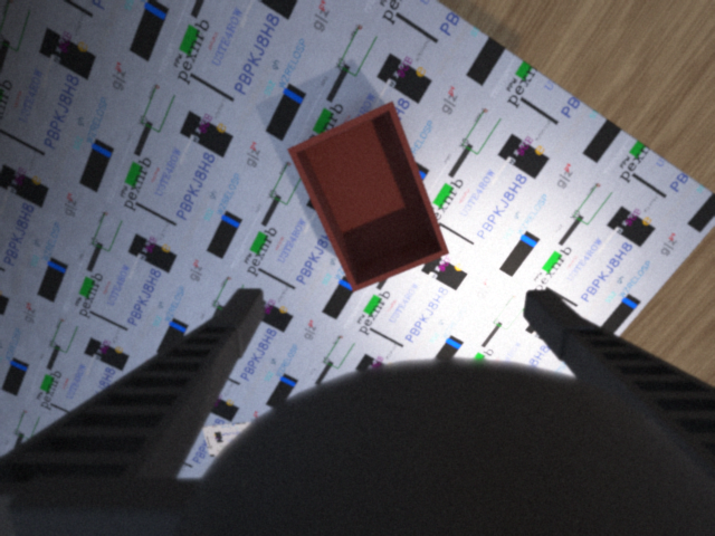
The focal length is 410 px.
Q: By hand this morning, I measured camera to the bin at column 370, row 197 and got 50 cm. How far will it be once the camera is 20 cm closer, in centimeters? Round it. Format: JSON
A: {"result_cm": 30}
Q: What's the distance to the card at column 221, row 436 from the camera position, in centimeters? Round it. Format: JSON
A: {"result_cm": 61}
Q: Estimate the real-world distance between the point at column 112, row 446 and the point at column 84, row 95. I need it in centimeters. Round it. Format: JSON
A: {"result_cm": 53}
